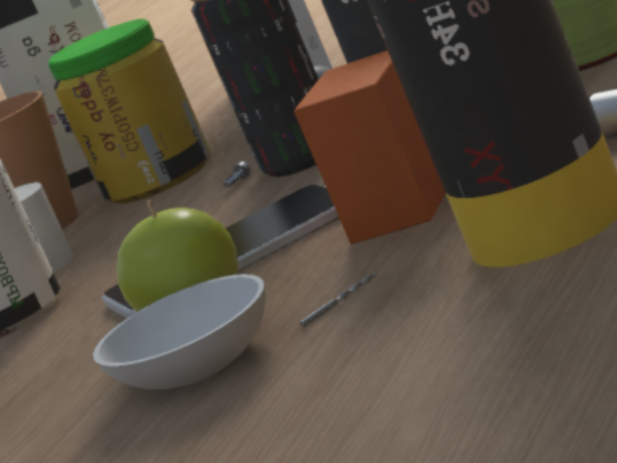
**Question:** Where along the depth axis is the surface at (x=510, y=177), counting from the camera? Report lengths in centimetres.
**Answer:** about 98.5 cm

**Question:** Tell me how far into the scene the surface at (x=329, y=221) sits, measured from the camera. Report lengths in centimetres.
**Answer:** about 120.4 cm

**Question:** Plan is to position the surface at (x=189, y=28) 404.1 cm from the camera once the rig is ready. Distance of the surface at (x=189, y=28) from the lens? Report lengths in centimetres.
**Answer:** about 207.3 cm

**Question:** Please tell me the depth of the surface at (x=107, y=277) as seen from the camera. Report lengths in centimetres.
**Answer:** about 129.3 cm

